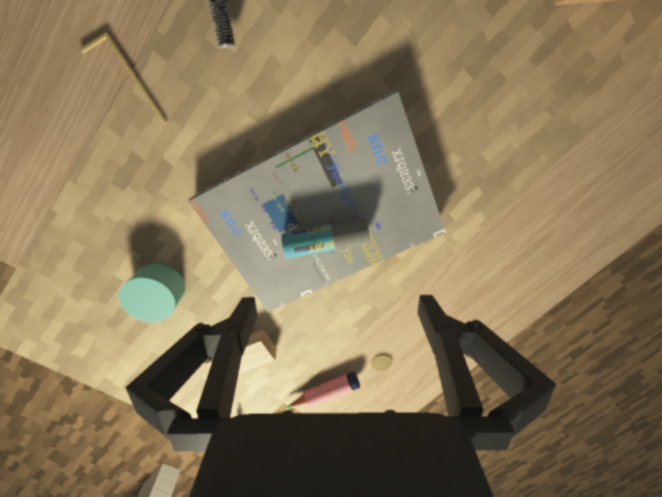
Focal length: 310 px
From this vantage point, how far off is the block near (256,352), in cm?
31.3 centimetres
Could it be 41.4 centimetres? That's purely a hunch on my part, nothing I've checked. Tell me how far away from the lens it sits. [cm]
31.3 centimetres
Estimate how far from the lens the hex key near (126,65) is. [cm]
21.6 centimetres
